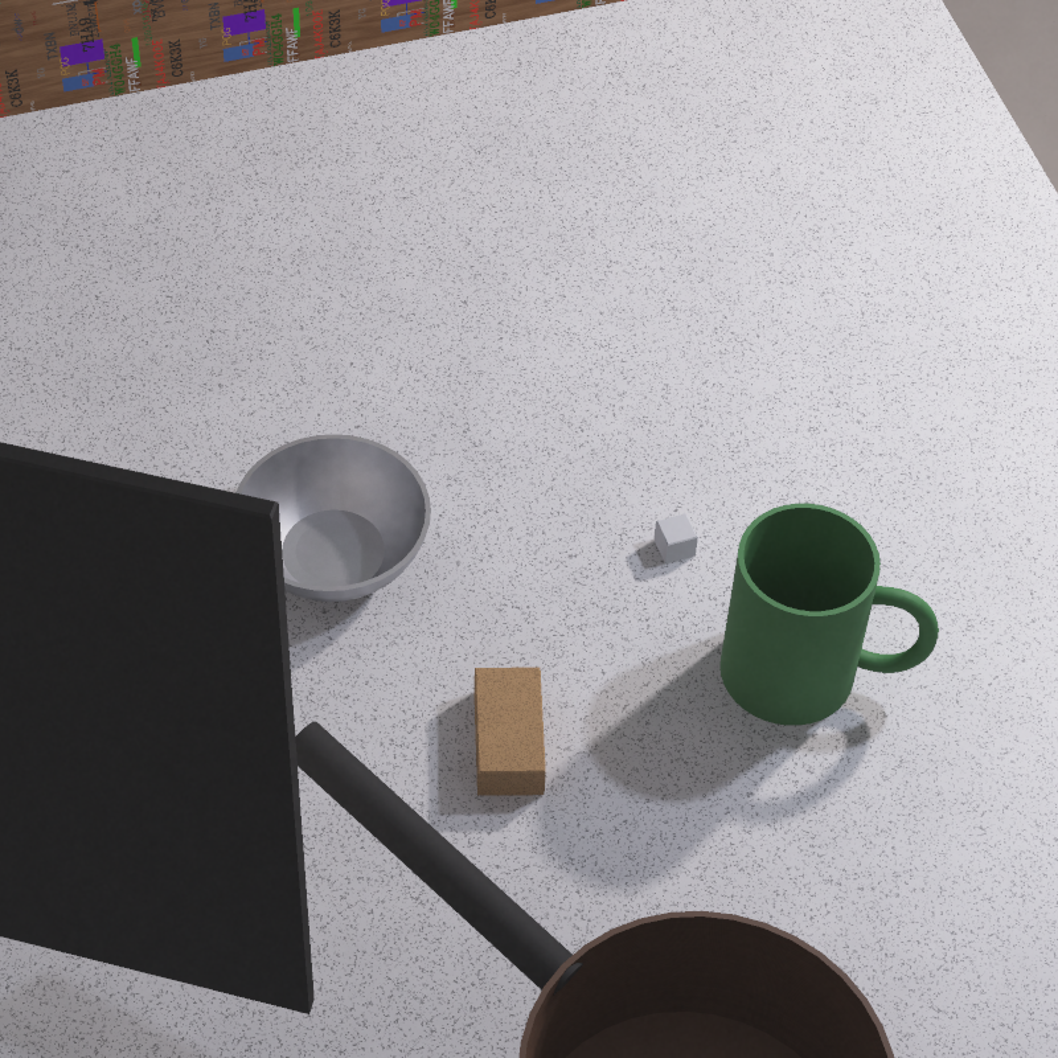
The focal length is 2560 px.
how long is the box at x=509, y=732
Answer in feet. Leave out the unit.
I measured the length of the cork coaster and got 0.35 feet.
0.2
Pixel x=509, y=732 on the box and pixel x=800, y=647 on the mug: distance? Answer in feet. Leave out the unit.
0.5
